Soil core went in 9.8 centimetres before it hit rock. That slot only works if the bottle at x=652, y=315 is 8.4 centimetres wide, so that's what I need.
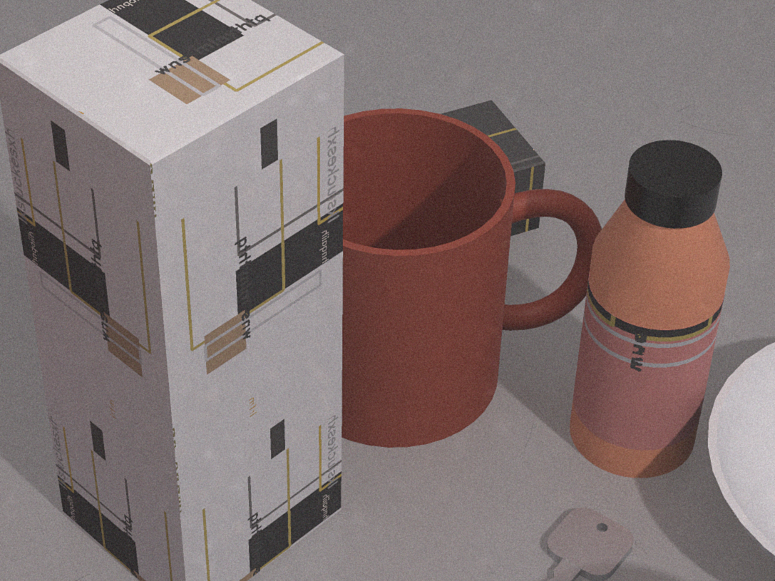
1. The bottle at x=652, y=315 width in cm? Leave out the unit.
4.5
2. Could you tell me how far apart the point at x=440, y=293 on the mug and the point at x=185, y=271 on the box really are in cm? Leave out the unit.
13.5
